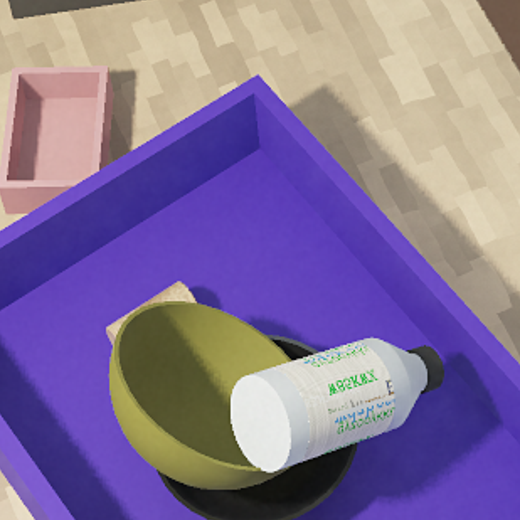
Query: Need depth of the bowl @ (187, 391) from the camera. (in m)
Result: I'd say 1.31m.
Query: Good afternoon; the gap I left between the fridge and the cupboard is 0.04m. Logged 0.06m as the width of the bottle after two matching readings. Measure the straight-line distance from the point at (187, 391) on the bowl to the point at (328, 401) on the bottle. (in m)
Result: I get 0.15m.
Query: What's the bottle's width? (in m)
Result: 0.06m wide.
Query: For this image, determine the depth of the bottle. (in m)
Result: The depth is 1.21m.
